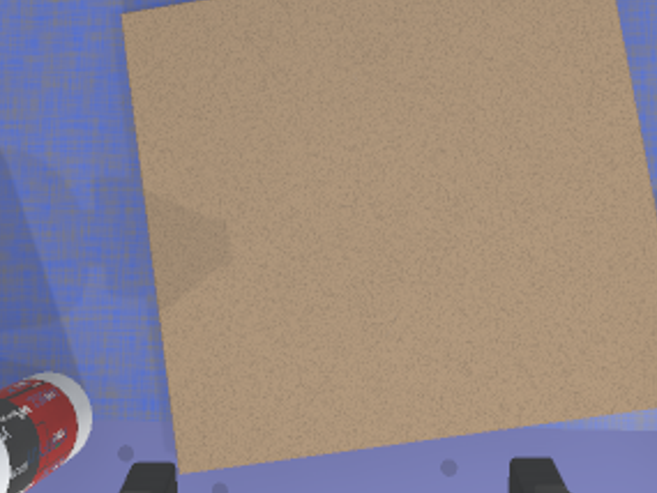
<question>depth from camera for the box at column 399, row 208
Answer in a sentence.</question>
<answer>I'd estimate 29.6 cm.</answer>
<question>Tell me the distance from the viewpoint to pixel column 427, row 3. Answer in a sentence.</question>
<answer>It's about 29.2 cm away.</answer>
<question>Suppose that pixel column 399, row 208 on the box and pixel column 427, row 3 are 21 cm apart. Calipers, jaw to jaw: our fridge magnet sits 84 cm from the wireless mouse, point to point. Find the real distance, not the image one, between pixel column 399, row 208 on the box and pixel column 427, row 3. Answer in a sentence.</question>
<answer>It's 21 cm, as stated.</answer>
